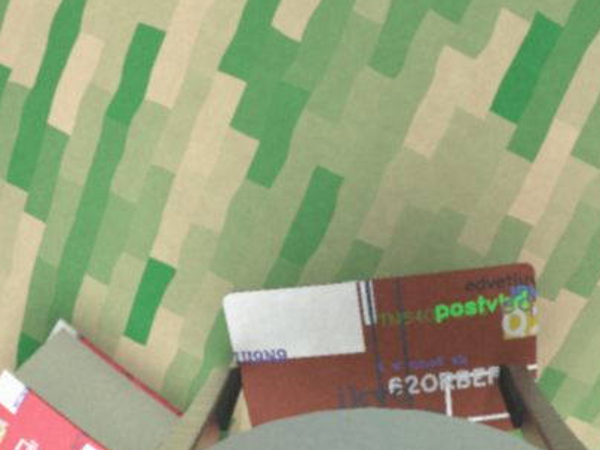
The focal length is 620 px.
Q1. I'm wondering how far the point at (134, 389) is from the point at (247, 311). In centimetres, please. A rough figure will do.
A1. 5 cm.

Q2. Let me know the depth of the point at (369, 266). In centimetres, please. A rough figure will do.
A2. 16 cm.

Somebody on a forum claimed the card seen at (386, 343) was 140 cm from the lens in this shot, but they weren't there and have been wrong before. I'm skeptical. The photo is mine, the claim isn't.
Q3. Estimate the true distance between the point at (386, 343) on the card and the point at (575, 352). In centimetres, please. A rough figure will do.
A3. 6 cm.

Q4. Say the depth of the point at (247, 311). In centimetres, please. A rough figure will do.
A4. 17 cm.

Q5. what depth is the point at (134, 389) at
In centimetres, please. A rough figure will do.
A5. 18 cm.

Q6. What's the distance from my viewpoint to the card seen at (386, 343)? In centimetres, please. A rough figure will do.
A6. 17 cm.

